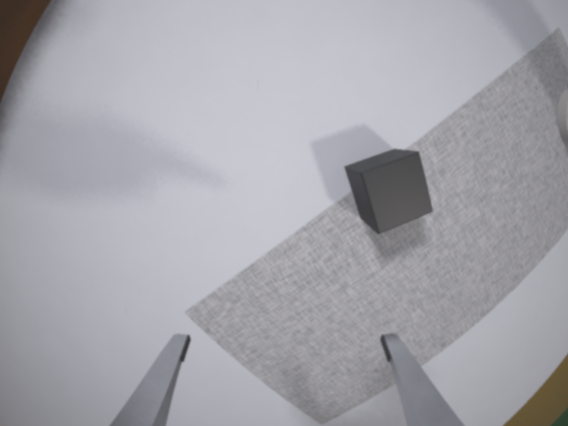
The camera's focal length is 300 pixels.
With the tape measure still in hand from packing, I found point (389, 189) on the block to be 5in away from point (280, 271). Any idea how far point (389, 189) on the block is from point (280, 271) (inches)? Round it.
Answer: 5in
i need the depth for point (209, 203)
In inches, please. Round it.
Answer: 10in
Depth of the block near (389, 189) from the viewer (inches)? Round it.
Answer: 8in
